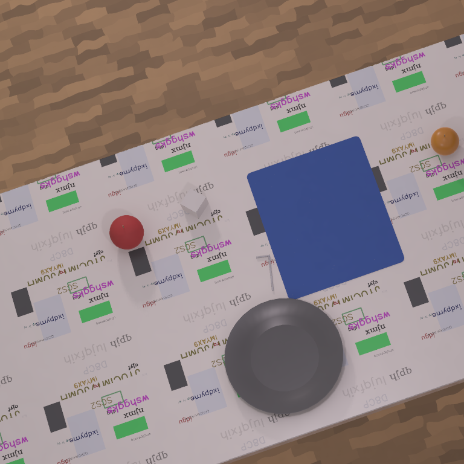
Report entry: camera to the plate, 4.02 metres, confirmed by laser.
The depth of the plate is 4.02 metres.
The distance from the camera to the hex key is 4.09 metres.
